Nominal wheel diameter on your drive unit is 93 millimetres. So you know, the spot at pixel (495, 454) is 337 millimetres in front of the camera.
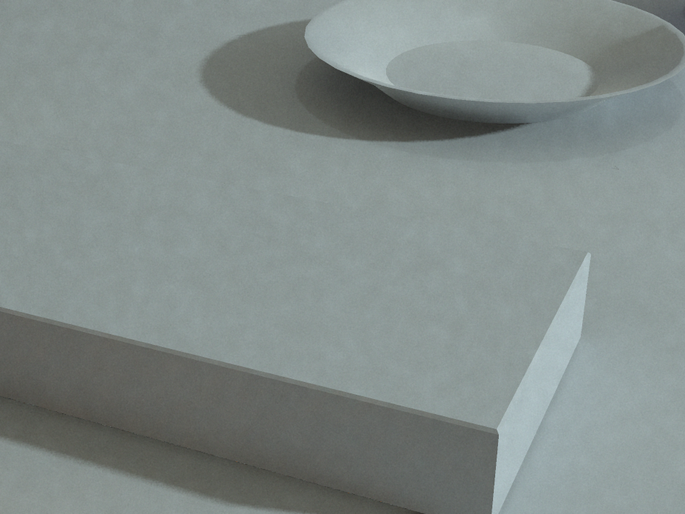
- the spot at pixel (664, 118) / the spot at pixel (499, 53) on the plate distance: 113 millimetres
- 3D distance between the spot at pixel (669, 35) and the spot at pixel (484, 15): 116 millimetres
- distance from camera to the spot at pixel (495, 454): 337 millimetres
